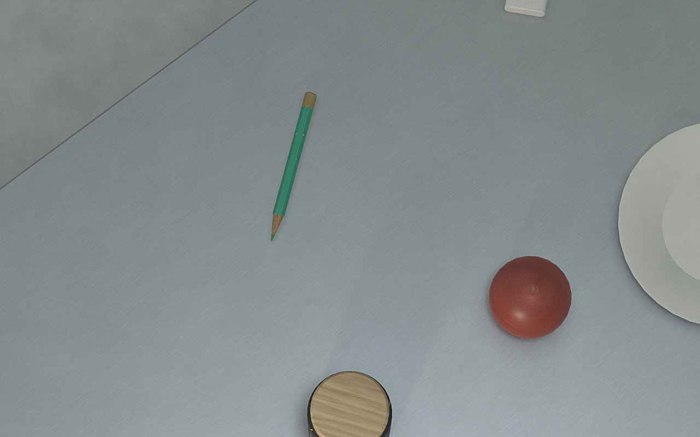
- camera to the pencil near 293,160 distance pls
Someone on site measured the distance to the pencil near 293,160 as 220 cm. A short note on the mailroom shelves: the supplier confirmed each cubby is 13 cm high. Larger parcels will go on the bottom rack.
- 220 cm
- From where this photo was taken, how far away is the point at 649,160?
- about 220 cm
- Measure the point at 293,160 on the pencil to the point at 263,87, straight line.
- about 6 cm
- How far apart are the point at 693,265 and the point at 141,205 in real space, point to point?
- about 42 cm
